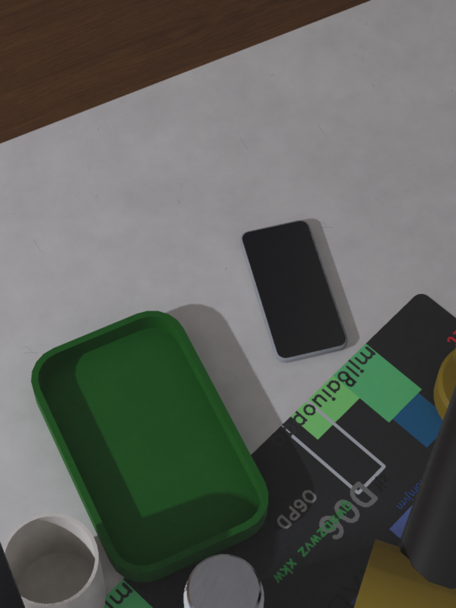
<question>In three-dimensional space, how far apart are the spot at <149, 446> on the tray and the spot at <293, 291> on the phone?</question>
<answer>0.7 feet.</answer>
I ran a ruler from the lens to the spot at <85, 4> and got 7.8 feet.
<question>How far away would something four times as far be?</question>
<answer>31.2 feet.</answer>
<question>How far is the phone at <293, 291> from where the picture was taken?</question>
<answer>4.6 feet.</answer>
